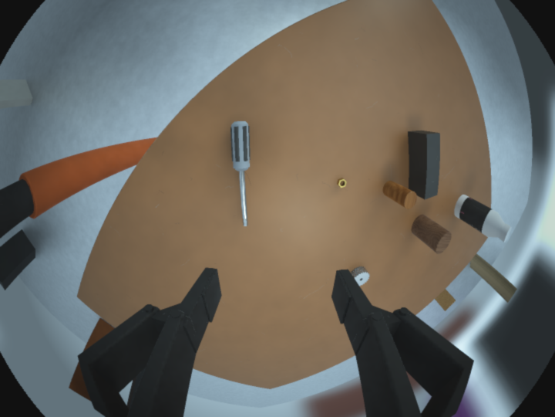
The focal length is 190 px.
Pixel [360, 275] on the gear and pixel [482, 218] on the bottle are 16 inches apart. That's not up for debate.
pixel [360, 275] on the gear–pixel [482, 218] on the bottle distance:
16 inches
